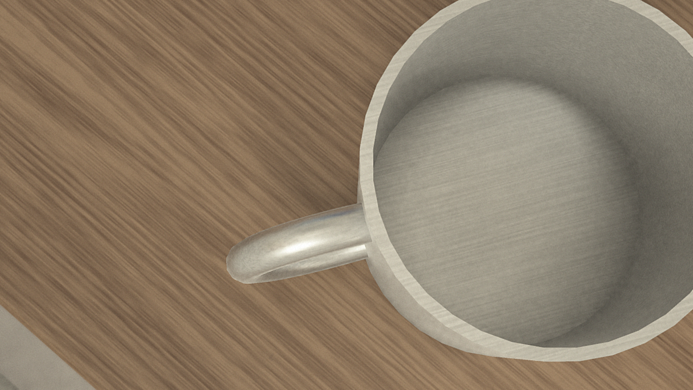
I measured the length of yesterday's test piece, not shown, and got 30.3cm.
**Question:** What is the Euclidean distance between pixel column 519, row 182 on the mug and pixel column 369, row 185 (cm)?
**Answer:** 9.1

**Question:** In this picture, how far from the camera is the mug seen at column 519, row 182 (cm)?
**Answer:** 30.4

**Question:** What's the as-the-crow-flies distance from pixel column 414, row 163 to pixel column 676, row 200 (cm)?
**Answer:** 7.8

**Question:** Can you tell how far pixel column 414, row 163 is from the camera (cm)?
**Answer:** 30.5

